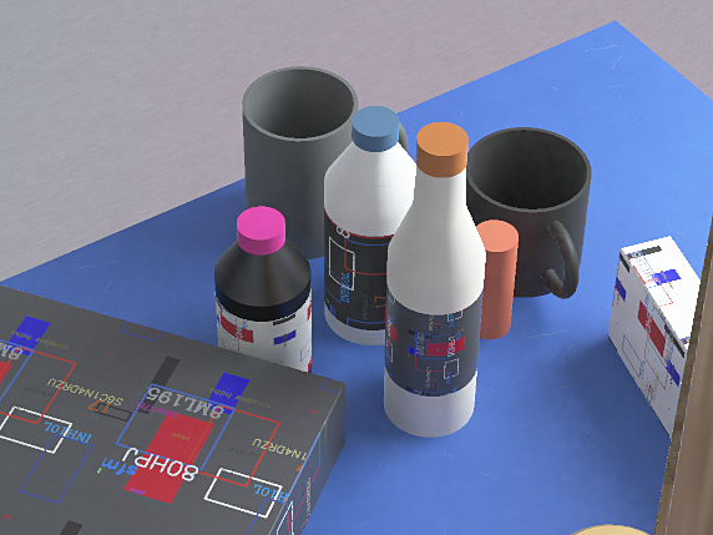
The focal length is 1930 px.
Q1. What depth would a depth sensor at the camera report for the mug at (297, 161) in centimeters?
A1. Approximately 130.6 centimeters.

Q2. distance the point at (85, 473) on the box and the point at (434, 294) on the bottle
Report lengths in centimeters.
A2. Approximately 23.4 centimeters.

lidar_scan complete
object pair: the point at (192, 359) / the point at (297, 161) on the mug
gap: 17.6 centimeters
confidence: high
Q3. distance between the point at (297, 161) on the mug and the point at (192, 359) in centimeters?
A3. 17.6 centimeters.

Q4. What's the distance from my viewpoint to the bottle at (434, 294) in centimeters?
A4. Approximately 123.3 centimeters.

